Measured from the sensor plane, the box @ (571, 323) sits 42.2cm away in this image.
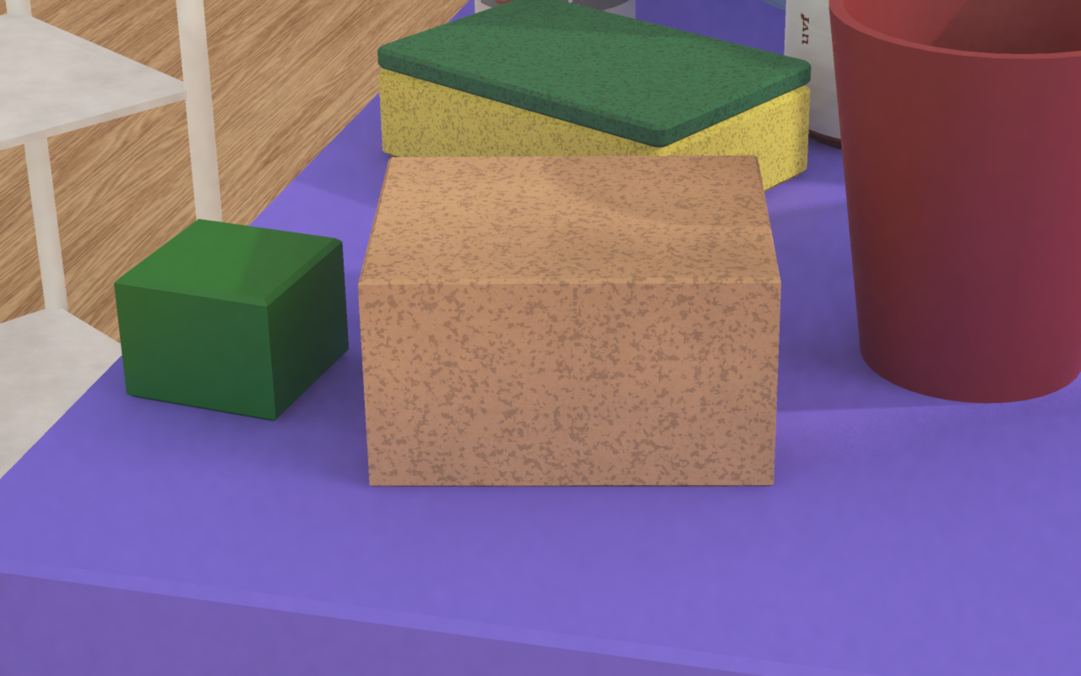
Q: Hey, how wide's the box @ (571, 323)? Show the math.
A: Distance from the camera = 42.2 cm (from the question)
Edge pixels: (360, 321), (779, 321)
Size in the image = 779 − 360 = 419 px
Focal length ≈ 2120 px
Physical size = distance from the camera × size in the image ÷ focal length = 42.2 × 419 ÷ 2120 = 8.3 cm
